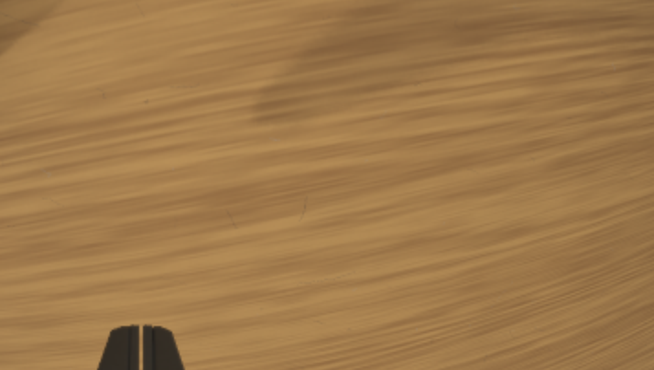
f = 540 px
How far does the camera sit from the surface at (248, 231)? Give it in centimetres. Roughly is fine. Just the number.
15
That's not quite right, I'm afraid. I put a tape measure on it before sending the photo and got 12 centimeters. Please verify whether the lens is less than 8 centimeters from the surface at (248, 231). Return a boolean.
false
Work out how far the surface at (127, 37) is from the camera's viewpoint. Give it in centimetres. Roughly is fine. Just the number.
9
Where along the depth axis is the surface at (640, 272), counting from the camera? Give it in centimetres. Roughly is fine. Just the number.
19
